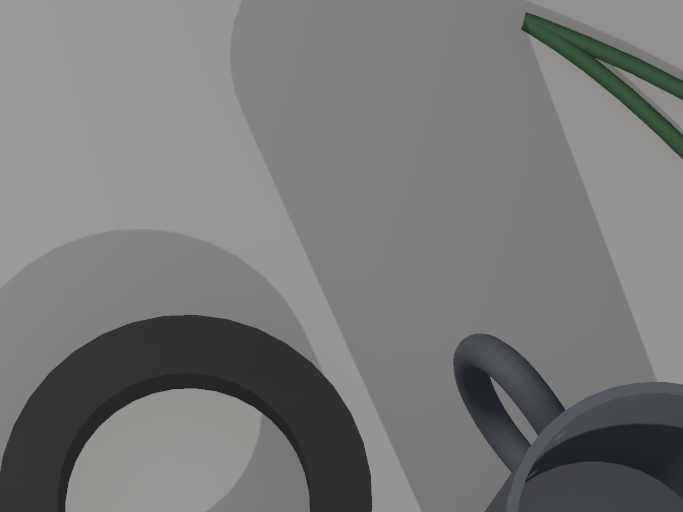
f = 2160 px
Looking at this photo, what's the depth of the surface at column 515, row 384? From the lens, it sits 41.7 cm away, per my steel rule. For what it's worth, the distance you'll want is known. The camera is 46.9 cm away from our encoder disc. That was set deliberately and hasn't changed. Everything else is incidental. 41.7 cm
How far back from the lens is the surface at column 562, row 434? 41.7 cm
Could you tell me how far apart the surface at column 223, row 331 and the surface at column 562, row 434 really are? 9.1 cm
